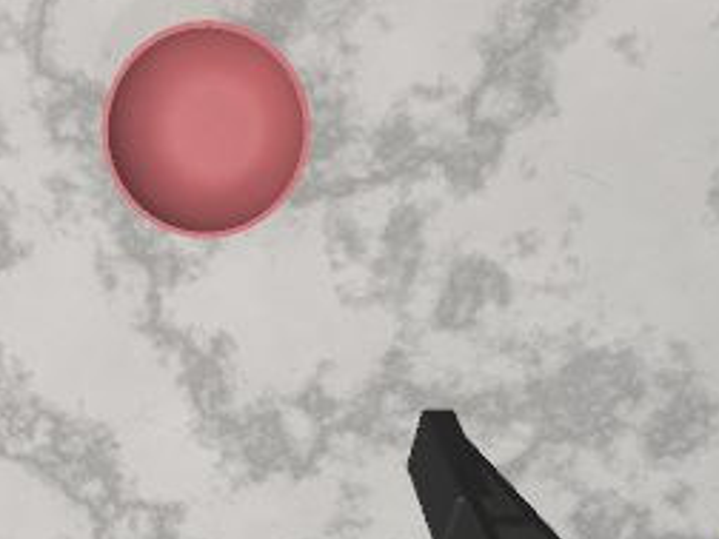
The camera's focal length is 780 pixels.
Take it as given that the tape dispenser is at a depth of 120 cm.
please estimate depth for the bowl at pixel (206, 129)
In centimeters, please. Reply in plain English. Close to 39.5 cm.
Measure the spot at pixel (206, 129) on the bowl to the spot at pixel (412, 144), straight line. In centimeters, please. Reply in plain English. 10.1 cm or so.
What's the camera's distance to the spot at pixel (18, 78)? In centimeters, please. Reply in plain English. It's 38.6 cm away.
